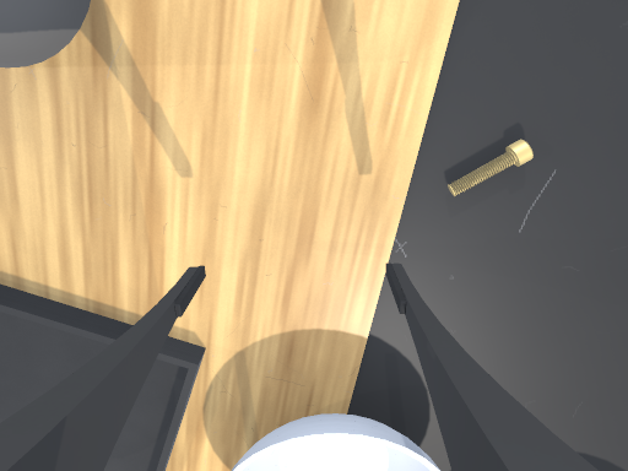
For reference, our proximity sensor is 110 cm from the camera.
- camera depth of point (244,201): 16.3 cm
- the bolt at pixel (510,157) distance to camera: 15 cm
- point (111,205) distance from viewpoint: 16.5 cm
